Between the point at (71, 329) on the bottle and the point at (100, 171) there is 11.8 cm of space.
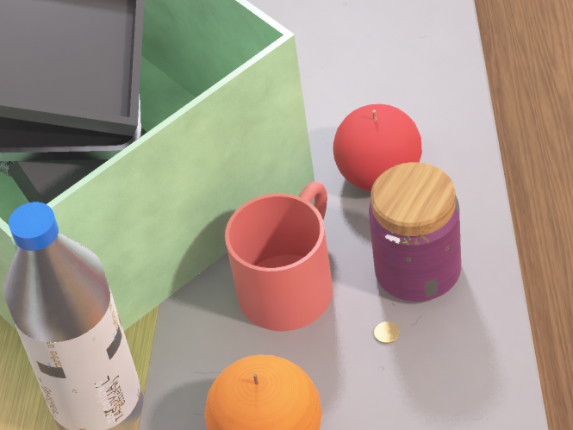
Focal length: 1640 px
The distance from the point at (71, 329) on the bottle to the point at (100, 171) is 11.8 cm.
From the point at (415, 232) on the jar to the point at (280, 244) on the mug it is 13.7 cm.
